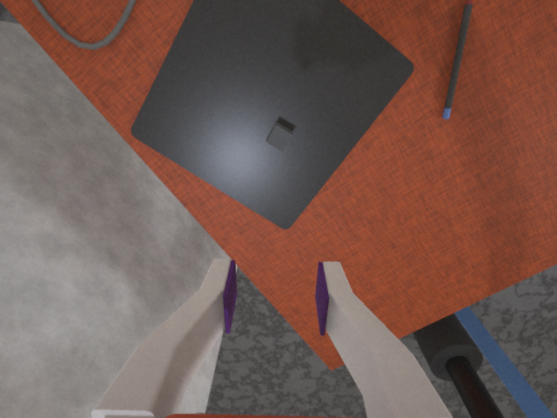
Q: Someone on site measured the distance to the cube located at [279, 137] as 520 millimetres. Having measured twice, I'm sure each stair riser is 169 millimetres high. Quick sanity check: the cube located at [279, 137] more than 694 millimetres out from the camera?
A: No
